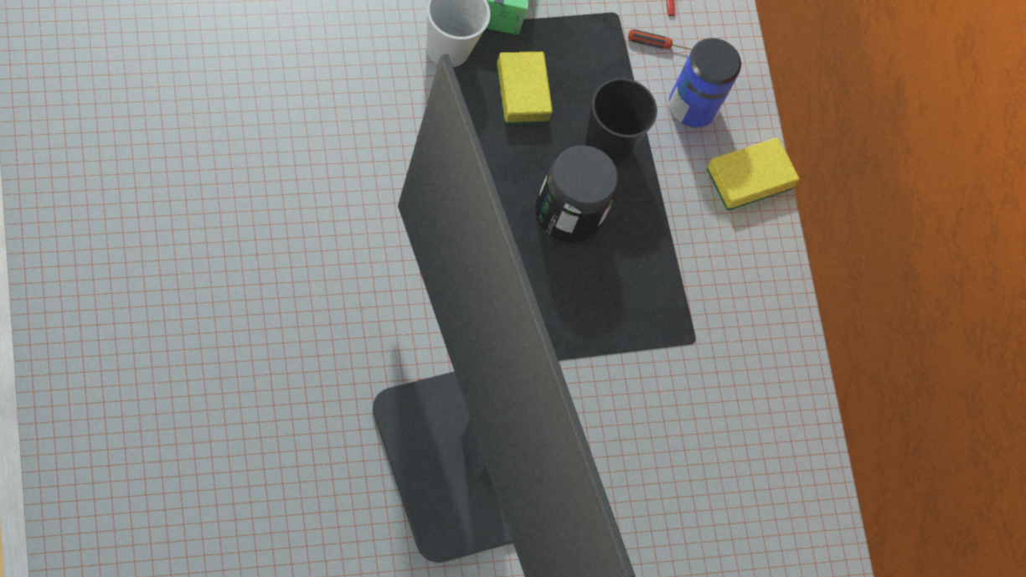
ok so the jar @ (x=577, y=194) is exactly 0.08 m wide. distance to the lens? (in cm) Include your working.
Real size = 8.0 cm (from the question)
Edge pixels: (544, 180), (609, 207)
Apparent size = sqrt((609 - 544)^2 + (207 - 180)^2) = 70 px
Focal length ≈ 2290 px
Depth = focal length * real size / apparent size = 2290 * 8.0 / 70 = 261.7 cm
